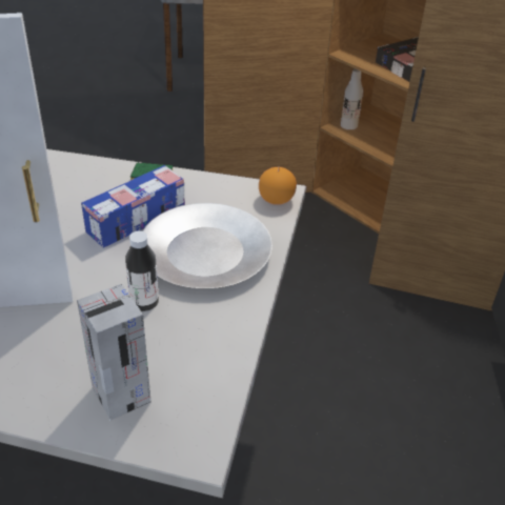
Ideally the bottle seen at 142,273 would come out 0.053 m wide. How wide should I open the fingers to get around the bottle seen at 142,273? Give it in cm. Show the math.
Distance from the camera ≈ 118.0 cm
Endpoints: (127, 272), (156, 270)
Span in the image = √((156 − 127)² + (272 − 270)²) = 29 px
Focal length ≈ 680 px
True span = distance from the camera × span in the image / focal length = 118.0 × 29 / 680 = 5.0 cm
